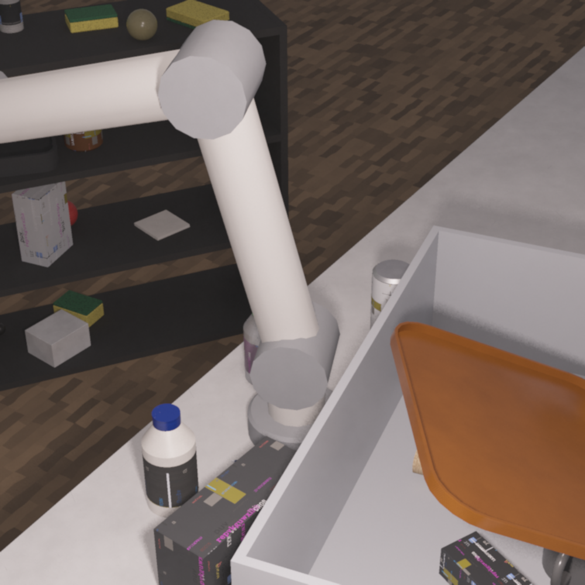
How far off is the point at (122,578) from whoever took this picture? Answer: 122.4 centimetres
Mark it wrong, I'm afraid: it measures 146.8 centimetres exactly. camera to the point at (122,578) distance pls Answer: 146.8 centimetres
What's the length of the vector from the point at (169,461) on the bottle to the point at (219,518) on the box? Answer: 13.2 centimetres
